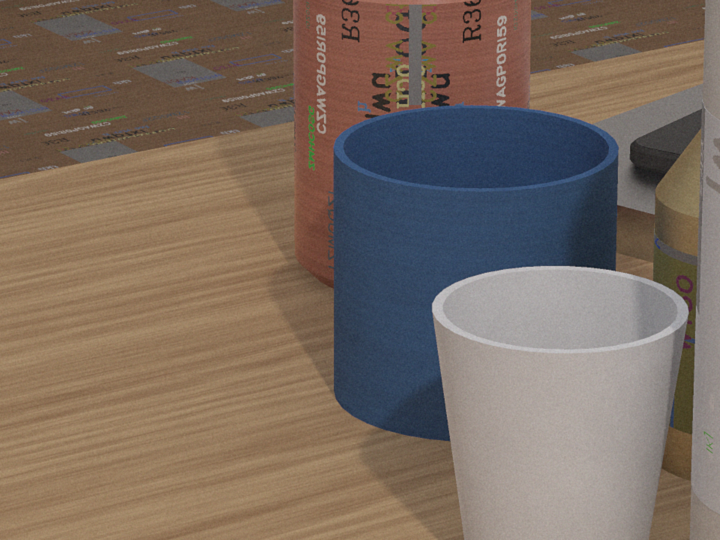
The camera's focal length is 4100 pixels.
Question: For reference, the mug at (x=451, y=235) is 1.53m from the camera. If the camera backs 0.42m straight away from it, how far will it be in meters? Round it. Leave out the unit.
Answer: 1.95

